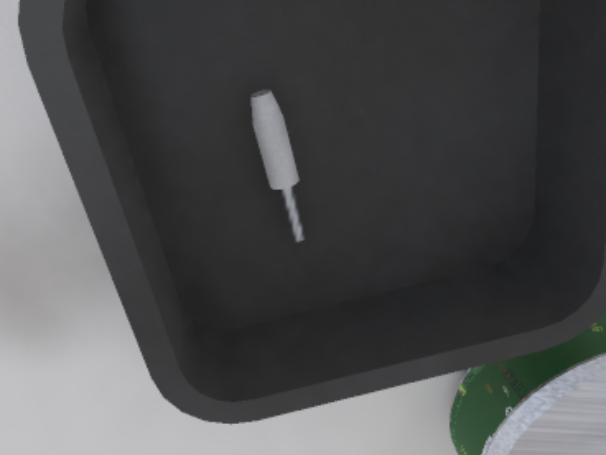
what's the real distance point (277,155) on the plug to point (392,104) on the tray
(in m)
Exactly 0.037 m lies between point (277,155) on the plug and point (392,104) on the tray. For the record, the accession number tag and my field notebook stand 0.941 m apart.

0.037 m

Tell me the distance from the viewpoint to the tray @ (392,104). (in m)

approx. 0.181 m

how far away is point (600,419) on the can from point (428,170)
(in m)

approx. 0.1 m

